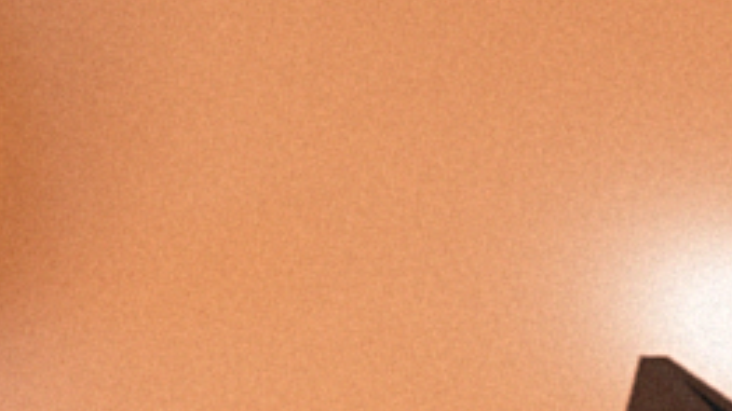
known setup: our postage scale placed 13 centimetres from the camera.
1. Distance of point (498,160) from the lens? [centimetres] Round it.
22
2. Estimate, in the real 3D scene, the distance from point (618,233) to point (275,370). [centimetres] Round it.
9
